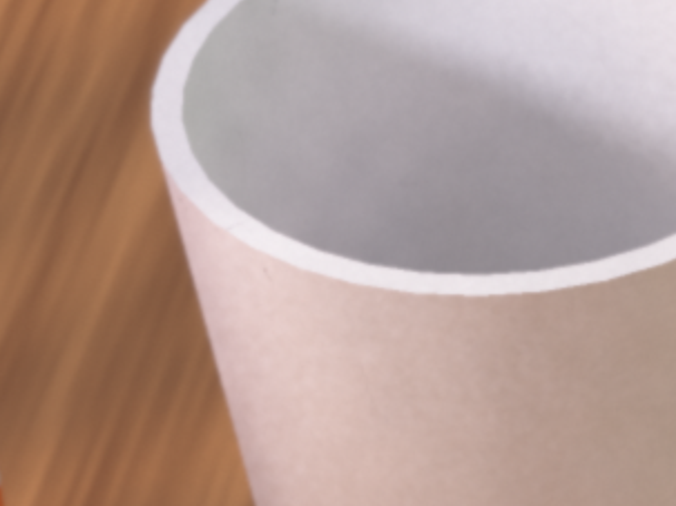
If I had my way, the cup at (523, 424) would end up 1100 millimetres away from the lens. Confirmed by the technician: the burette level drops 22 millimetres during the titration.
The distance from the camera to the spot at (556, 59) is 438 millimetres.
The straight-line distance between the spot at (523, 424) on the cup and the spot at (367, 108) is 58 millimetres.
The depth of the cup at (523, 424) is 391 millimetres.
